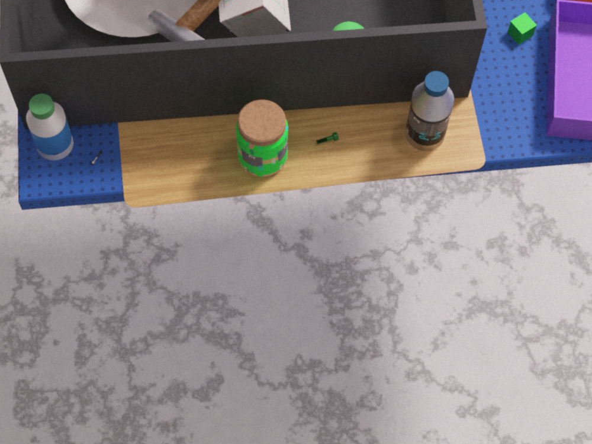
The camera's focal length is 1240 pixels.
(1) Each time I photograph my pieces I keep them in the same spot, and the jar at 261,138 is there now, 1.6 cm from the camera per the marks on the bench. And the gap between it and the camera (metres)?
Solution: I think there's been a mix-up: it looks like 1.55m, not 1.6 cm.
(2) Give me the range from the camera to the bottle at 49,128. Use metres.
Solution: 1.57m
